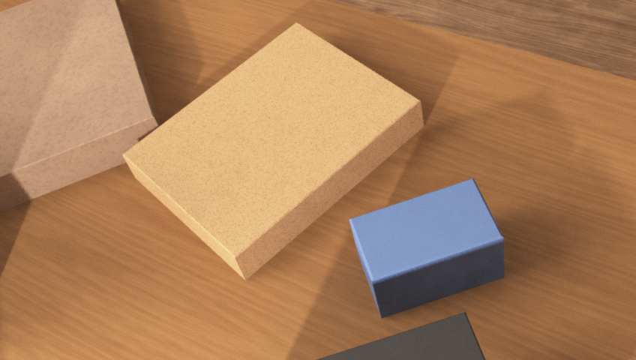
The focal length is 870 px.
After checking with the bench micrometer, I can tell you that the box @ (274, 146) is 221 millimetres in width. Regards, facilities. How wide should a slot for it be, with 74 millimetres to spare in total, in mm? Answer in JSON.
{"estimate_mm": 295}

